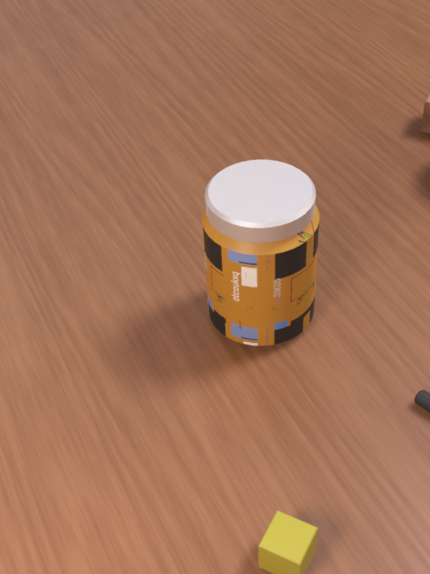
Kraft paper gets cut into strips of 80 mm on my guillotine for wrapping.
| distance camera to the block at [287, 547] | 407 mm |
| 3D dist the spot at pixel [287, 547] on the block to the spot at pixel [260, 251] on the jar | 166 mm |
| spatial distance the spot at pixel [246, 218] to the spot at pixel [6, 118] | 374 mm |
